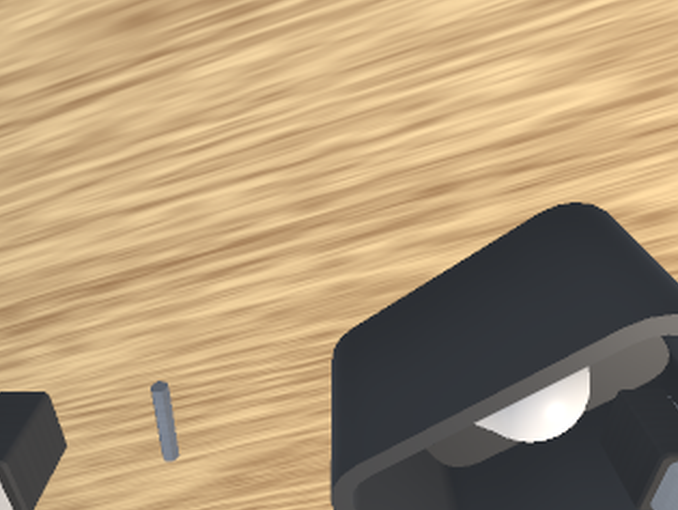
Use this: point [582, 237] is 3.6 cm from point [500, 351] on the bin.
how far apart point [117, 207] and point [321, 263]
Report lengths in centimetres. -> Straight line: 5.7 centimetres.
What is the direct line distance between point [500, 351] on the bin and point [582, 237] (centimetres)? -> No need to estimate: it's 3.6 centimetres.
